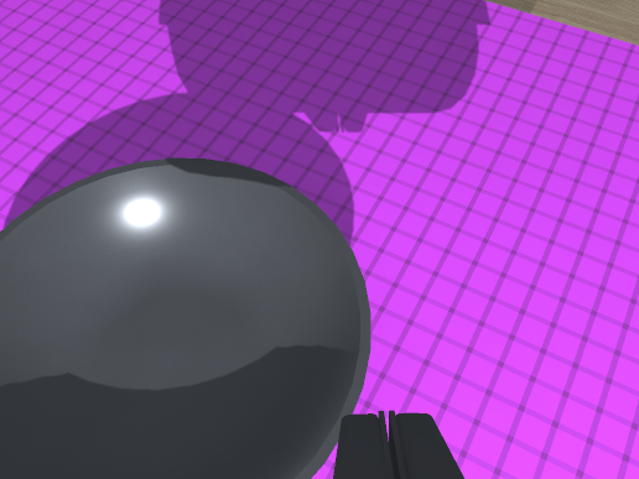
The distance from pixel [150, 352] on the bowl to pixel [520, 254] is 133mm.
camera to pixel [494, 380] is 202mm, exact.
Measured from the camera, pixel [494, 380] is 202mm away.
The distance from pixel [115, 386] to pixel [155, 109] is 127mm.
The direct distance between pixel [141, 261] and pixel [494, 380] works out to 126mm.
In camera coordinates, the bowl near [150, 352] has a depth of 209mm.
